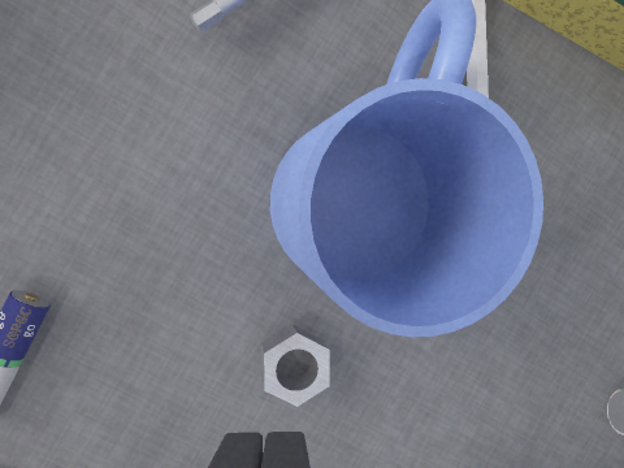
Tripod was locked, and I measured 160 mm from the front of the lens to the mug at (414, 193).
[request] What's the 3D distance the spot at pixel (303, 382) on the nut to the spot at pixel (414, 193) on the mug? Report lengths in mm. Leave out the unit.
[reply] 68
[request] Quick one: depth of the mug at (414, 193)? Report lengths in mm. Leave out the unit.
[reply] 160
